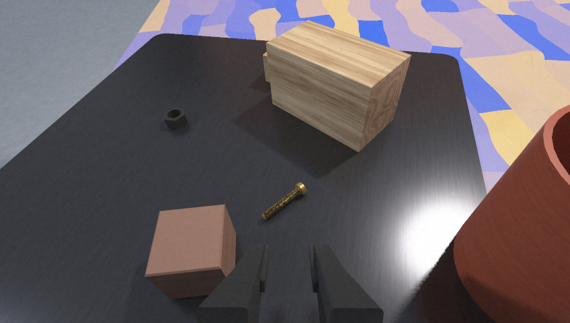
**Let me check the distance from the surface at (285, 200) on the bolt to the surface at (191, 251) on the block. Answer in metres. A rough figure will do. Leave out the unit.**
0.08

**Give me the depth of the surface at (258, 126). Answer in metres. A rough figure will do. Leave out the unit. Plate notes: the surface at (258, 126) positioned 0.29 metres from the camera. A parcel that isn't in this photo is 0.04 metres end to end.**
0.29

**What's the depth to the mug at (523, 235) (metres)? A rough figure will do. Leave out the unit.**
0.13

